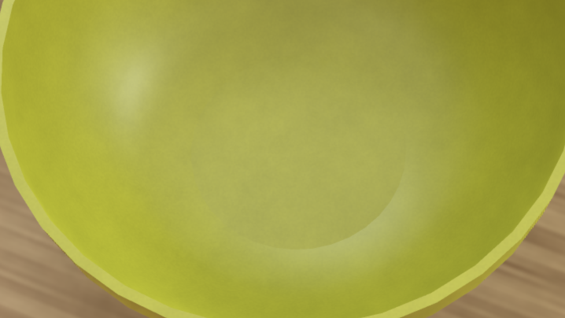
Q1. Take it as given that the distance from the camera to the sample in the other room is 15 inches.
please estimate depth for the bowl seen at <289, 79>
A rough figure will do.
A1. 22 inches

